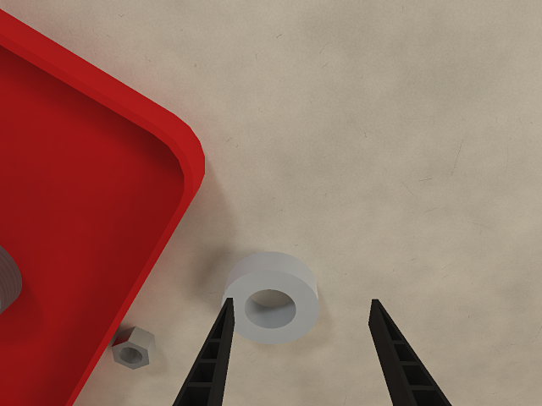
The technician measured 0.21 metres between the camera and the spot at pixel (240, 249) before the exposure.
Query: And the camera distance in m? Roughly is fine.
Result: 0.21 metres
